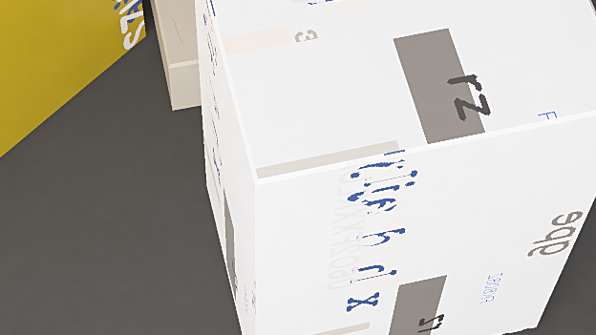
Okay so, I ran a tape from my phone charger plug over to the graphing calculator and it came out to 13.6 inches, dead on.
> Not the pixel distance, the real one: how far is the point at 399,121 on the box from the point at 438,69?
approximately 0.6 inches
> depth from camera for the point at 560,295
approximately 15.8 inches
